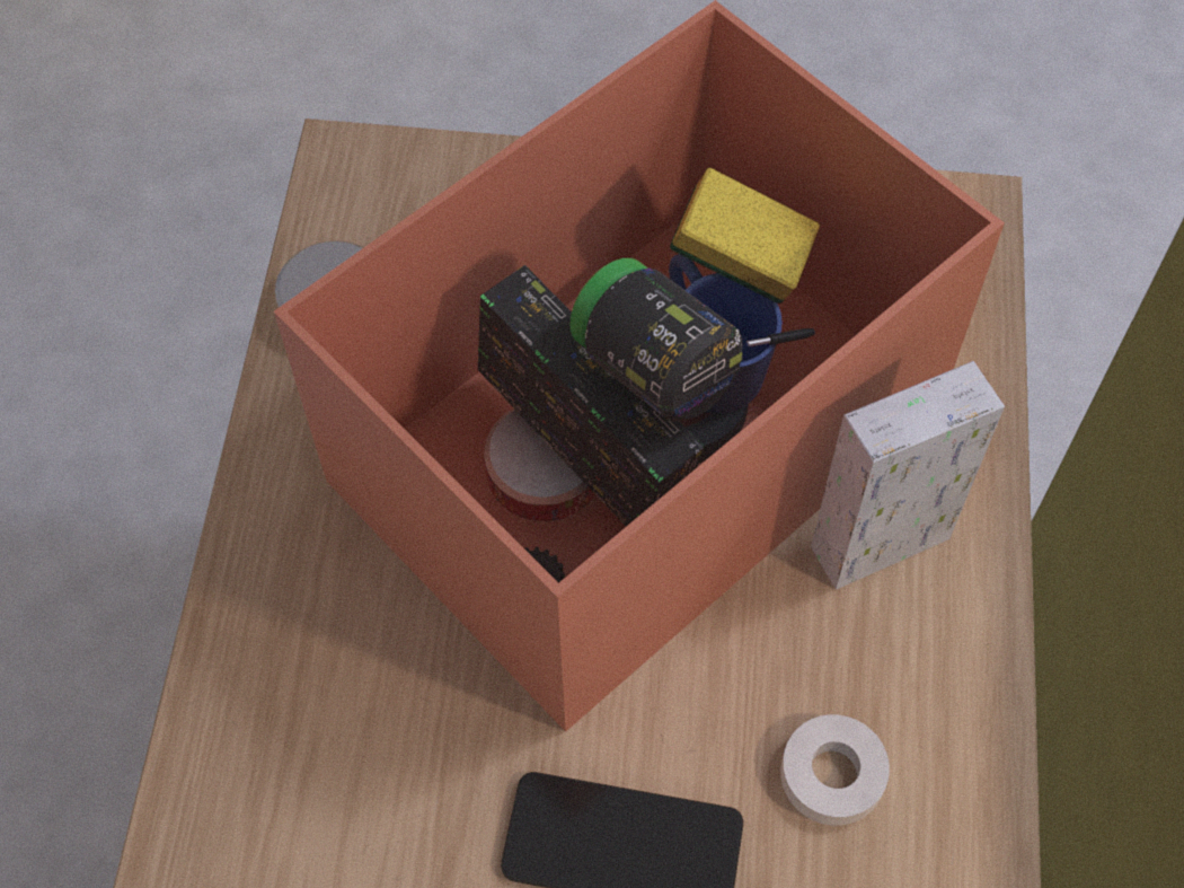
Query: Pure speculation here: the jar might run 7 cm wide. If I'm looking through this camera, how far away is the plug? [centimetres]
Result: 112.7
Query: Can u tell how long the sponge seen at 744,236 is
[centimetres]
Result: 9
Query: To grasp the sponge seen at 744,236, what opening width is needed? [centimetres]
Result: 6.3
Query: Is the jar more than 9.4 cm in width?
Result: no
